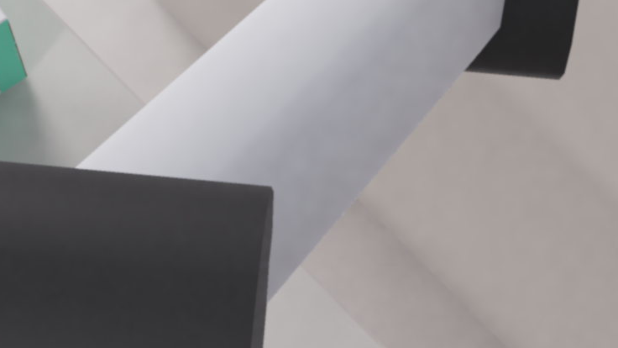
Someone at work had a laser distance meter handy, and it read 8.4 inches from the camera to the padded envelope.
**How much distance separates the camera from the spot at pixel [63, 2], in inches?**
70.6 inches.

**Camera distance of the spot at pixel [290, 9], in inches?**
22.4 inches.

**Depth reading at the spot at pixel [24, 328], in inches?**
17 inches.

